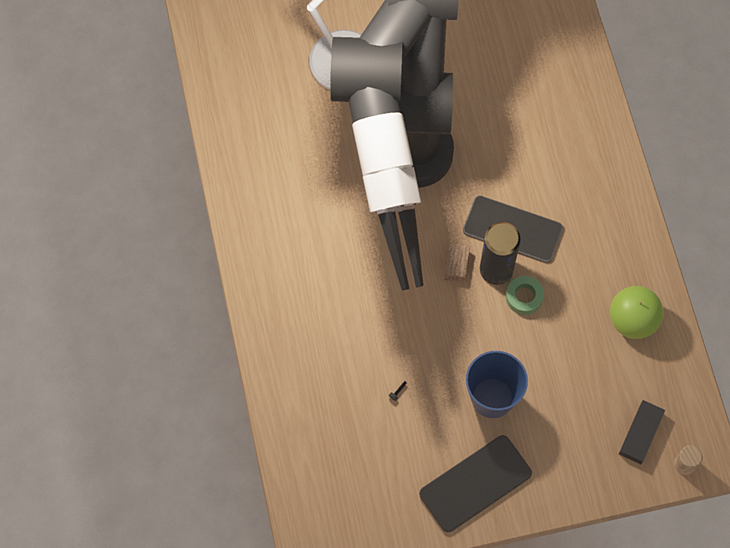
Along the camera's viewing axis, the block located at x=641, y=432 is 2.26 m out.
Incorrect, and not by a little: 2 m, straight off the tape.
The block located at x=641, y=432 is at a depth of 2 m.
